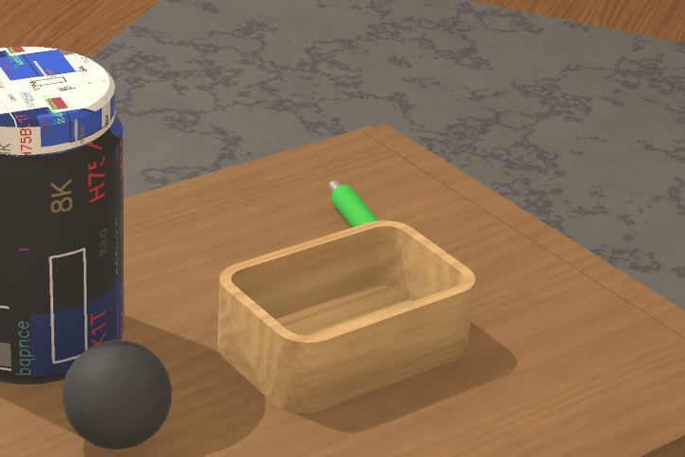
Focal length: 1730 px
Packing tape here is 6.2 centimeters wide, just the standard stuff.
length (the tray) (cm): 10.7
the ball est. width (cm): 3.9
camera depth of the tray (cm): 73
